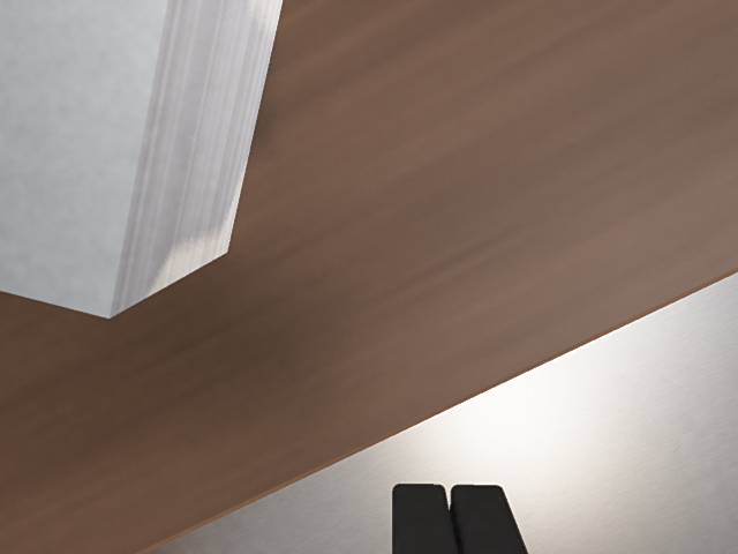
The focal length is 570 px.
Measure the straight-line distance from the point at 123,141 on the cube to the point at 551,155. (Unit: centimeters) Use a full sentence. As the crow flies, the point at 123,141 on the cube to the point at 551,155 is 8.6 cm.
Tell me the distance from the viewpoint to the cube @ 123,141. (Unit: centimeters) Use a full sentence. The cube @ 123,141 has a depth from the camera of 6.5 cm.
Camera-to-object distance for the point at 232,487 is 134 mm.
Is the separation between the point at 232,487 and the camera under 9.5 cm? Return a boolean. False
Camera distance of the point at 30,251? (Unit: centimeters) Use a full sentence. The depth of the point at 30,251 is 6.8 cm.
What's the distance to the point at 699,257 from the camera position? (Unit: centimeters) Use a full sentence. The distance between the lens and the point at 699,257 is 12.3 cm.
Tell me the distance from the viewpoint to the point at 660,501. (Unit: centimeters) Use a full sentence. The z-distance from the camera to the point at 660,501 is 109.1 cm.
